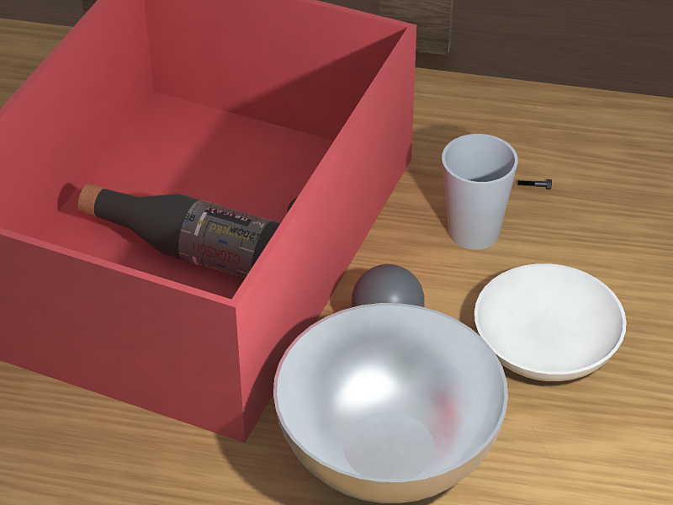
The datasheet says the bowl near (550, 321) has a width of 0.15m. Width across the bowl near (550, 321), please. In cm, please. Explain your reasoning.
Real size ≈ 15.0 cm (given)
There's nothing to calculate: the width is 15.0 cm.
